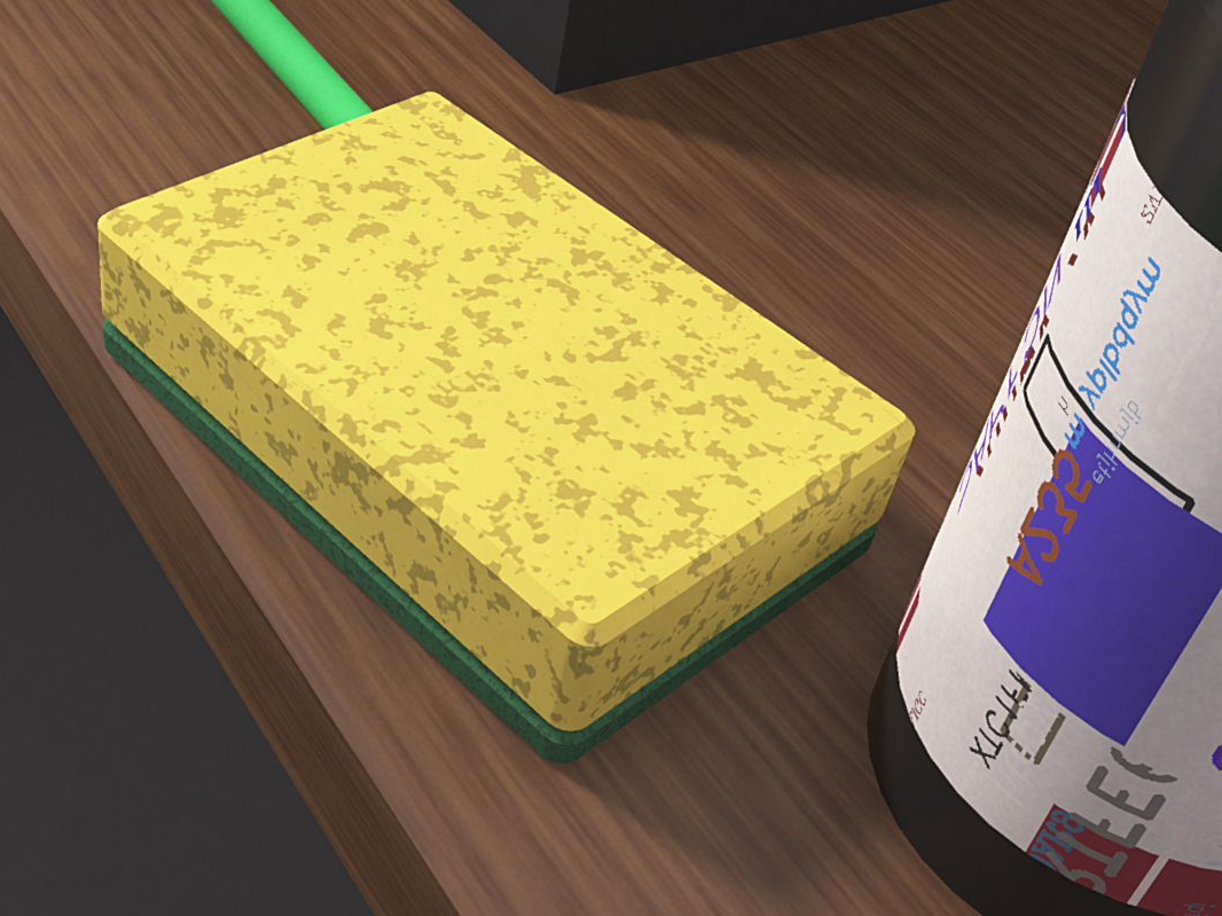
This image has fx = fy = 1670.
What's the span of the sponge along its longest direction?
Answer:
10.9 cm.
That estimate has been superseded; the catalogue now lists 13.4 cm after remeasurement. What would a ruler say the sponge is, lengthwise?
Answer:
13.4 cm.
